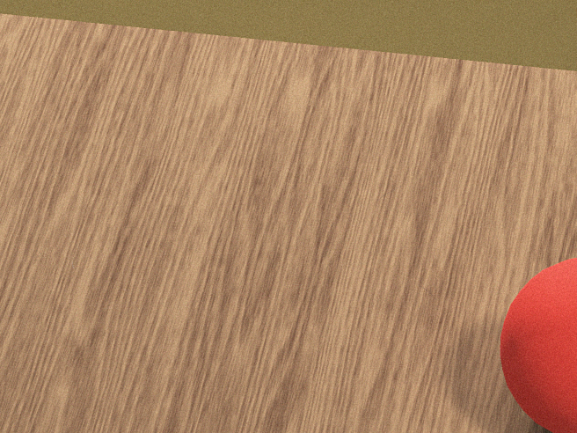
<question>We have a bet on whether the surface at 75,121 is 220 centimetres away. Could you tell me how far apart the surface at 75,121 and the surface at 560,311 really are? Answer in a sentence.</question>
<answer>That's roughly 29 centimetres.</answer>
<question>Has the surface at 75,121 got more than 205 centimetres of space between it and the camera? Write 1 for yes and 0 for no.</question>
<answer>0</answer>
